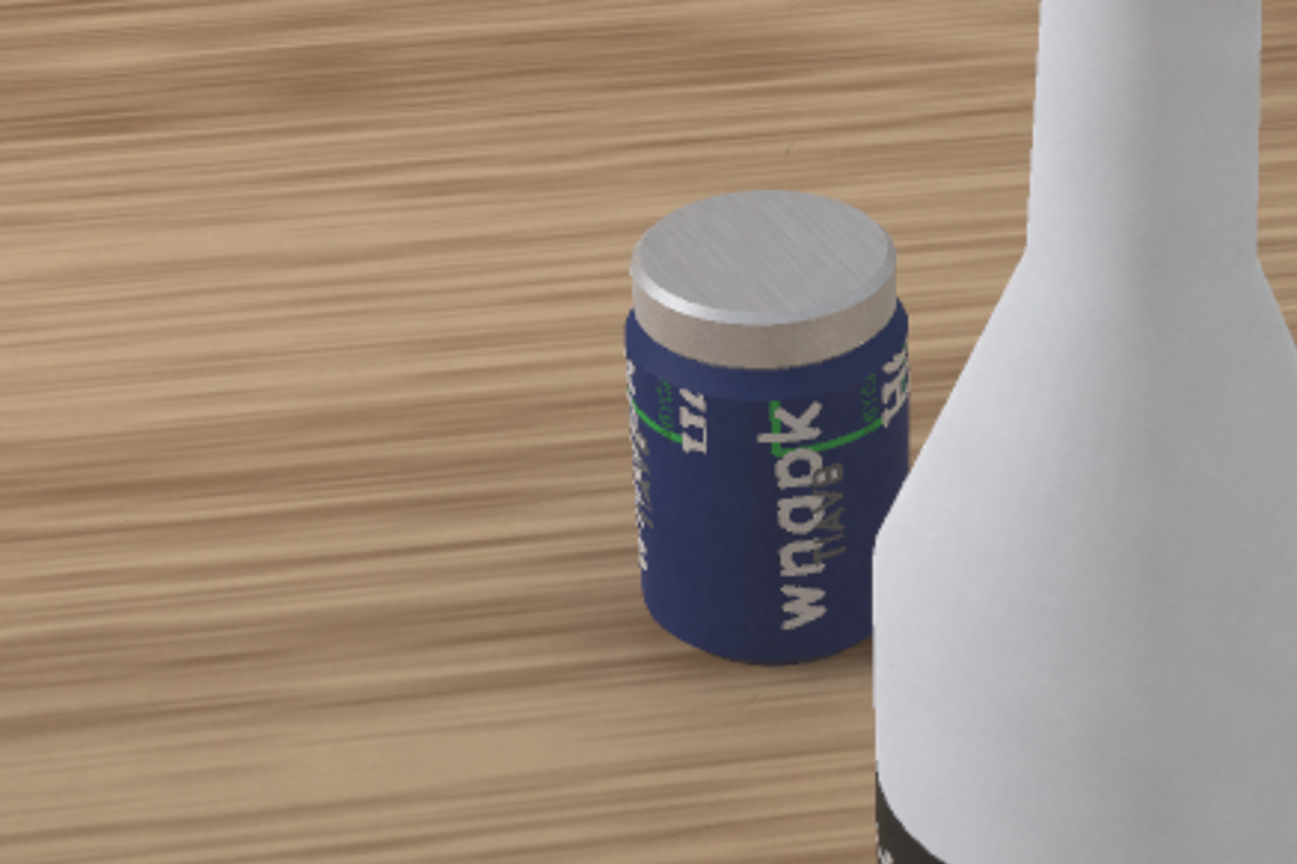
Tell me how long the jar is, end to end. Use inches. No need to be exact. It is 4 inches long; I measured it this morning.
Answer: 4 inches end to end.
